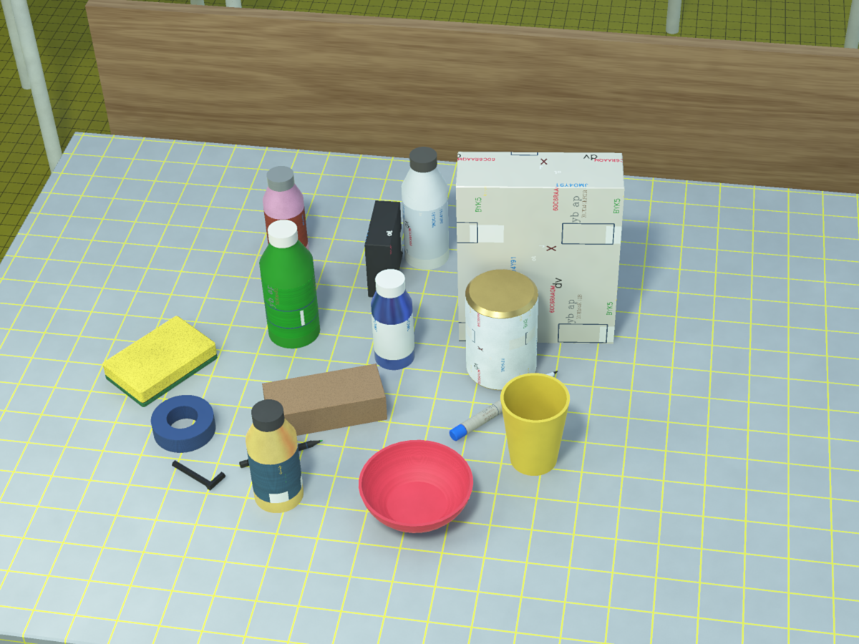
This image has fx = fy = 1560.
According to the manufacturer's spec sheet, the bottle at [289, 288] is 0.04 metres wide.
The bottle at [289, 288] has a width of 0.04 metres.
